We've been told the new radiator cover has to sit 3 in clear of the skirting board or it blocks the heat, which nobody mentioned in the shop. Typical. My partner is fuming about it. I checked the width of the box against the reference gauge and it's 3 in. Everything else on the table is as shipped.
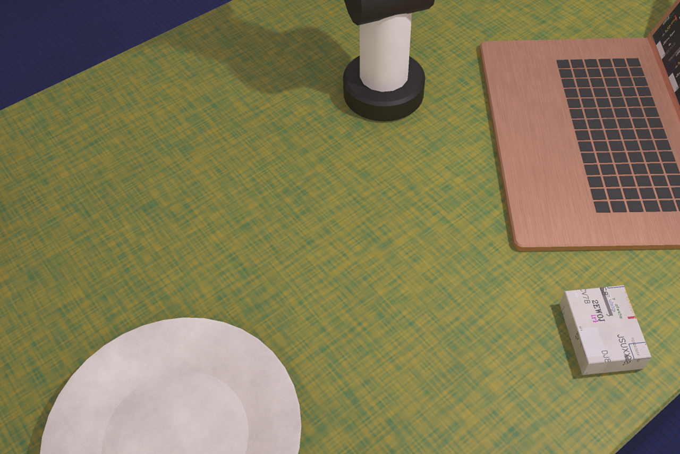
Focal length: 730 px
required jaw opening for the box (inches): 3
